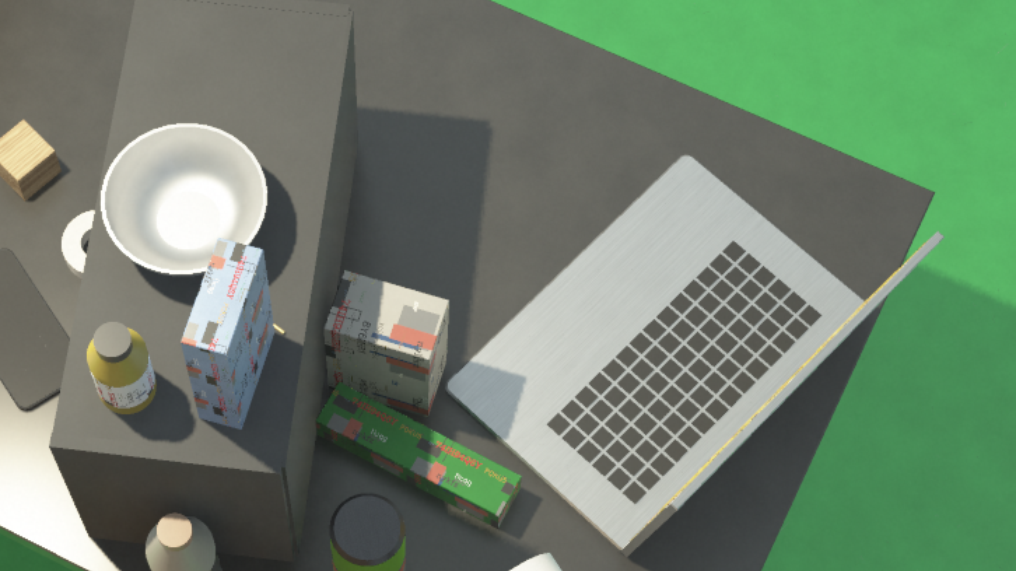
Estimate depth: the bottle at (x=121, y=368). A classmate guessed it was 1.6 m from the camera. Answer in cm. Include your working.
Physical size ~ 4.8 cm
Edge pixels: (92, 377), (149, 358)
Apparent size = sqrt((149 - 92)**2 + (377 - 358)**2) = 60 px
Focal length ~ 2280 px
Distance from the camera = focal length * physical size / apparent size = 2280 * 4.8 / 60 = 182.4 cm
